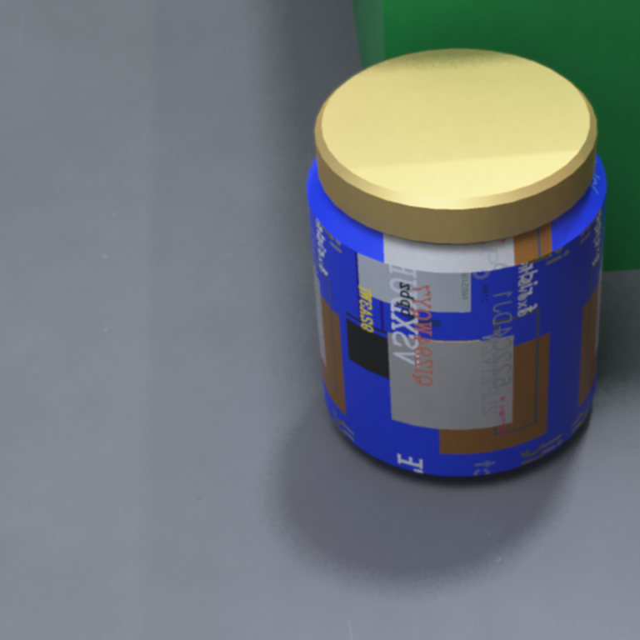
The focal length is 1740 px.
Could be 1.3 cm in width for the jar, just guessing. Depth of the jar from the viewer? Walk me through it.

True size ≈ 7.9 cm
Edge pixels: (314, 274), (602, 250)
Apparent size = √((602 − 314)² + (274 − 250)²) = 289 px
Distance from the camera = focal length × true size ÷ apparent size = 1740 × 7.9 ÷ 289 = 47.6 cm
